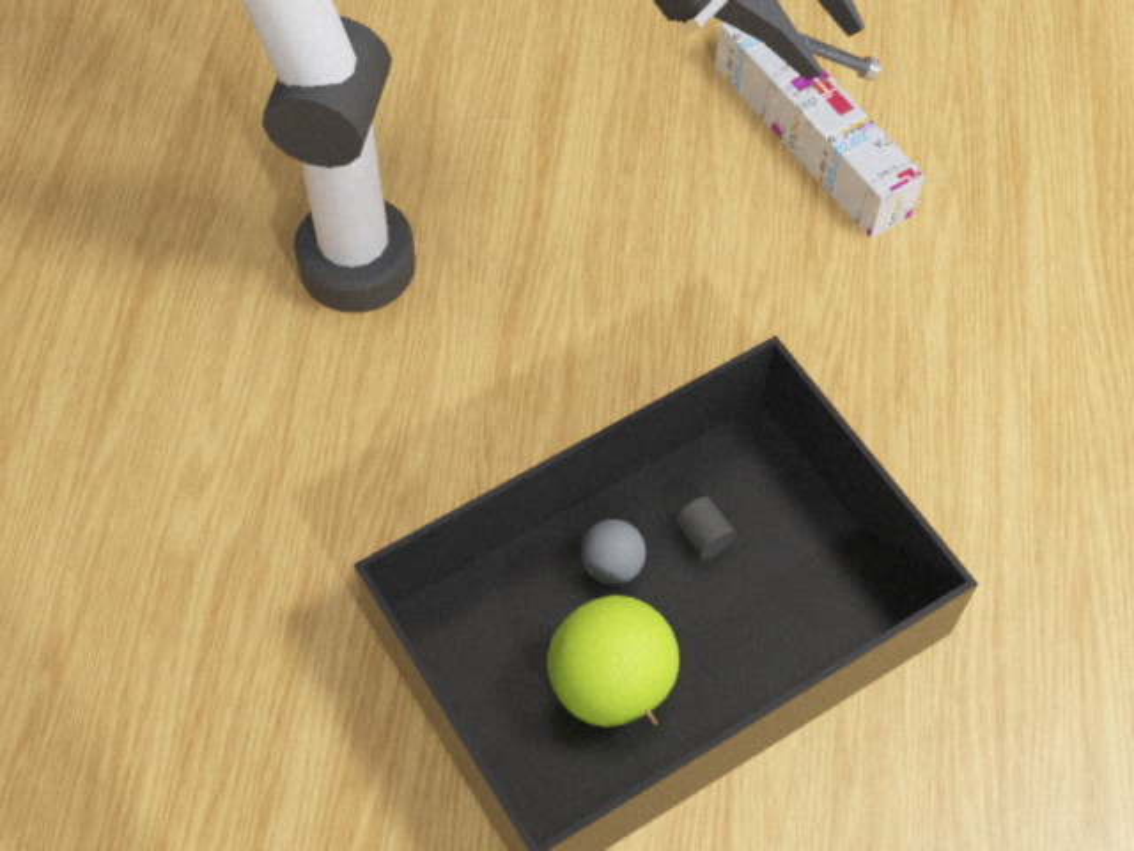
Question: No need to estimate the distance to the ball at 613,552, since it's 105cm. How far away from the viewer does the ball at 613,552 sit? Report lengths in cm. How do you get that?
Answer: Depth = 105.0 cm (your figure)
So the depth is 105.0 cm.
